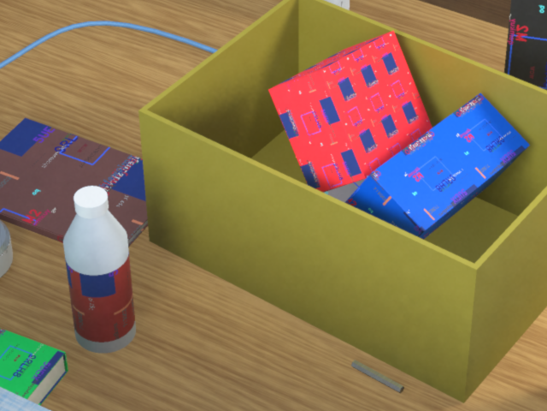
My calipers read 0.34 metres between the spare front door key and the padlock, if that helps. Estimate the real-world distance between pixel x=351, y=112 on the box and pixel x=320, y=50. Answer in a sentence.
I get 0.24 metres.
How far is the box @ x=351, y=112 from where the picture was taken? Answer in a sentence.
The depth is 1.51 metres.
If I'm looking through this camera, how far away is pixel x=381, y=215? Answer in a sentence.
Pixel x=381, y=215 sits about 1.48 metres away.
